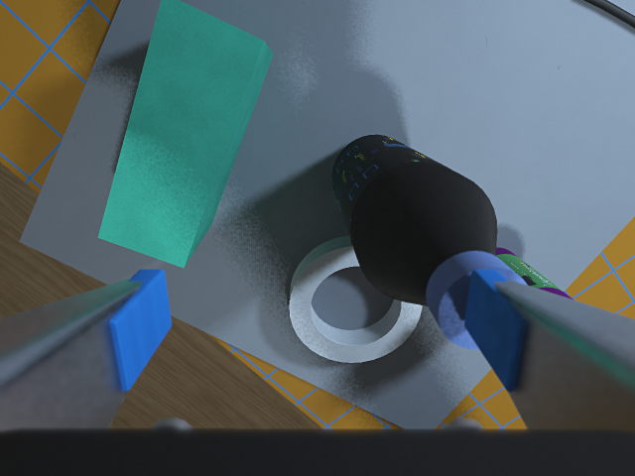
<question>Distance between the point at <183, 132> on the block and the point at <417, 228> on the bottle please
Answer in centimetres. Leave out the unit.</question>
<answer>14</answer>
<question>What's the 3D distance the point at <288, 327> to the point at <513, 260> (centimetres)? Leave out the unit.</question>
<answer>19.9</answer>
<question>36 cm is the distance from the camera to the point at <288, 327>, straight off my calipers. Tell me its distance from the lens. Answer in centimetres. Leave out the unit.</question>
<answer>36</answer>
